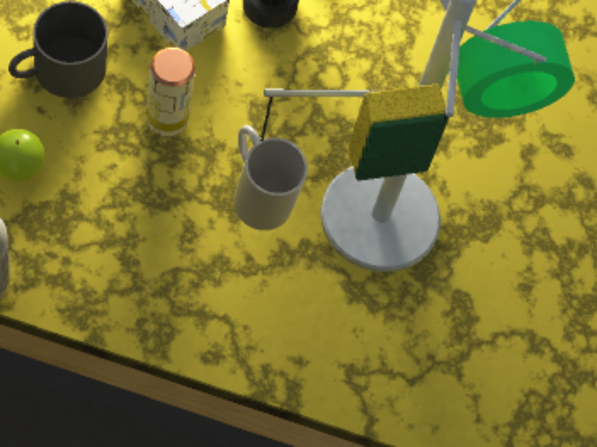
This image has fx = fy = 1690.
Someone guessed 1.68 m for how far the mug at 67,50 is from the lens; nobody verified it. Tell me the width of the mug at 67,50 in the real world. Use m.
I'd estimate 0.1 m.
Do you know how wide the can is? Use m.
0.05 m or so.
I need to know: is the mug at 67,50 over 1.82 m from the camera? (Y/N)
Y
